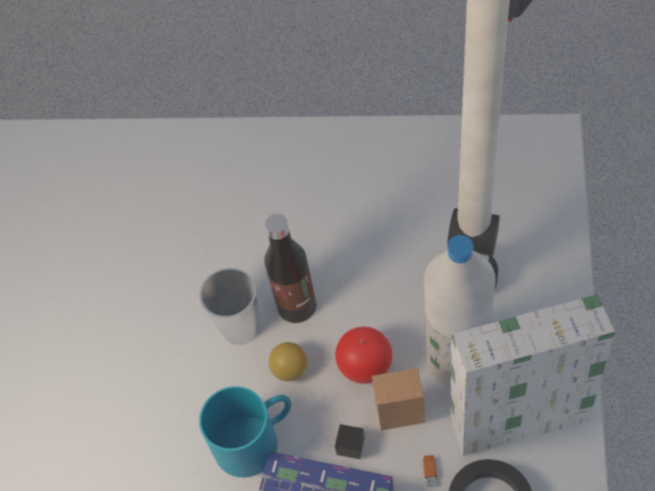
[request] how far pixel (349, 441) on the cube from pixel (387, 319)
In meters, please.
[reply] 0.21 metres
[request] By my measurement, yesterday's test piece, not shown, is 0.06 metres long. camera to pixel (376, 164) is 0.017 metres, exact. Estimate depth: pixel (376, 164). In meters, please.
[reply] 0.017 metres can't be right. It looks like about 1.72 metres.
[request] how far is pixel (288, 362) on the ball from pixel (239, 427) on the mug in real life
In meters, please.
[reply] 0.12 metres
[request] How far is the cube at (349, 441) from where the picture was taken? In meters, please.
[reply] 1.44 metres
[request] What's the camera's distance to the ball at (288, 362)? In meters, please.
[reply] 1.49 metres
